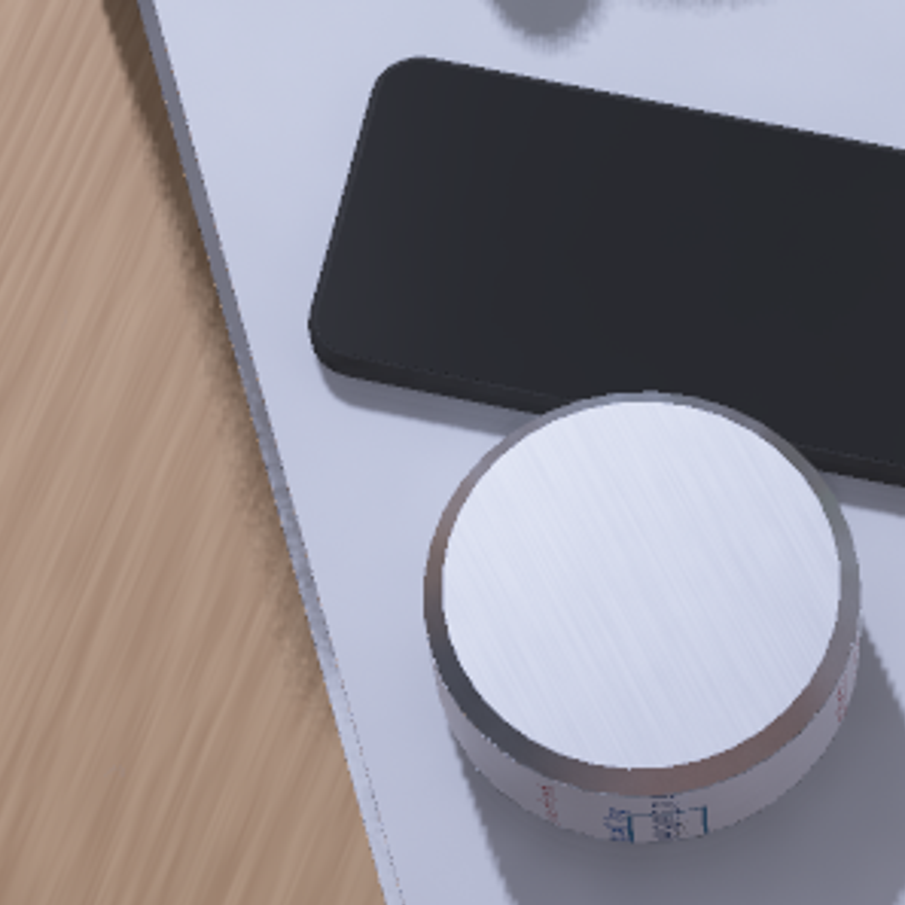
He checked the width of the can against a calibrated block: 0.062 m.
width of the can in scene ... 0.062 m.
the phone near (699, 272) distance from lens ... 0.762 m.
